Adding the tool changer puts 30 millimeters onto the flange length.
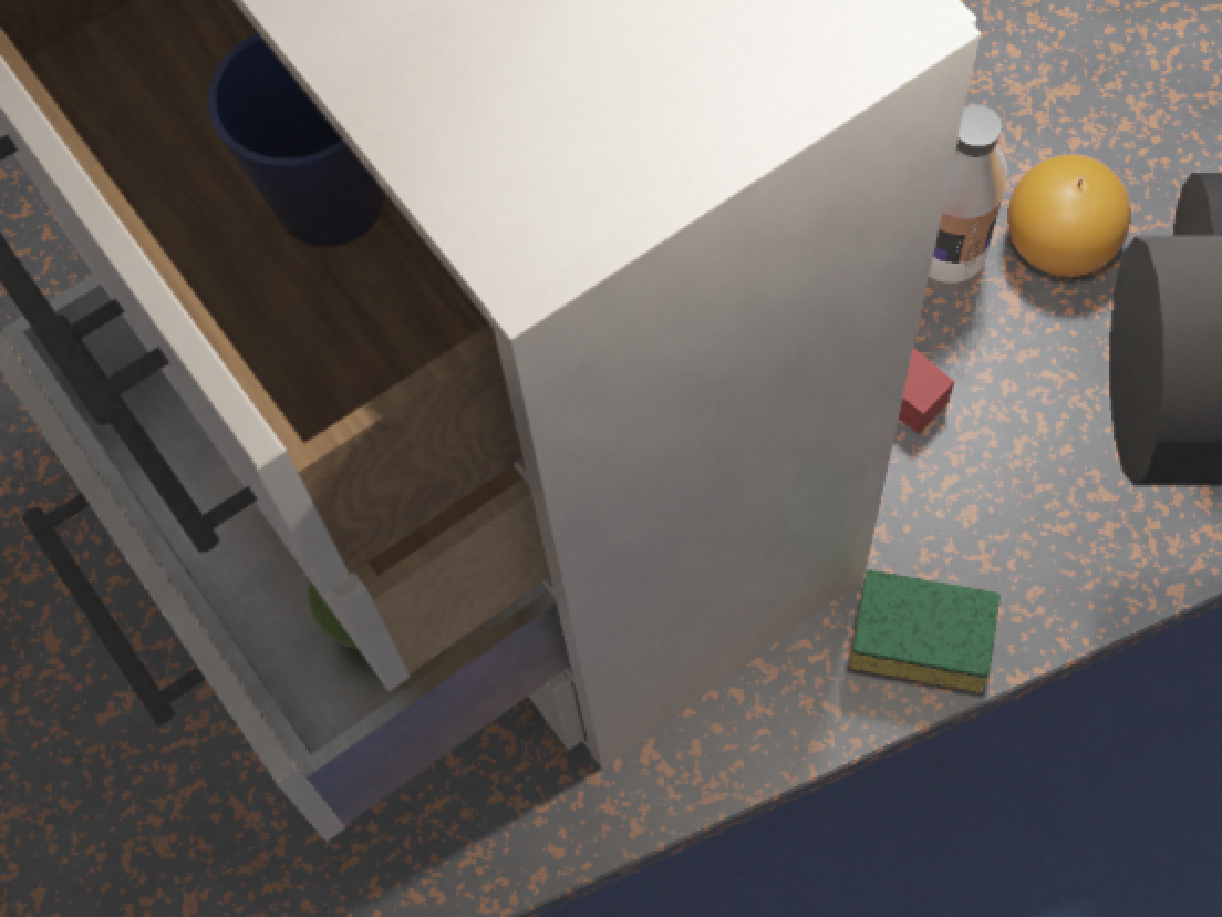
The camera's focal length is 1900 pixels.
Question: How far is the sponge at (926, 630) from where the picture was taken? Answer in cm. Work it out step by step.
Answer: Real span: about 8.5 cm
Endpoints: (857, 618), (992, 643)
Apparent span = sqrt((992 - 857)^2 + (643 - 618)^2) = 137 px
Depth = focal length * real span / apparent span = 1900 * 8.5 / 137 = 117.9 cm
